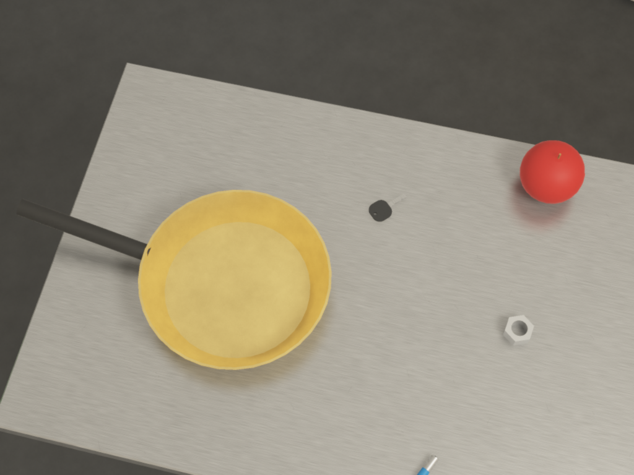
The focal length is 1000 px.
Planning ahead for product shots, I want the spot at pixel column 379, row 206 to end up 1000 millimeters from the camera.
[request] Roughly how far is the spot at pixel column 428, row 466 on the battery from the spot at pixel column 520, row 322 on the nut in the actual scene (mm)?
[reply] 216 millimeters
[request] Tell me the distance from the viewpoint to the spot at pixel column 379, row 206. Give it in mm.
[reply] 1324 millimeters
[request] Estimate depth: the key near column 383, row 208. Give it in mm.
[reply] 1323 millimeters
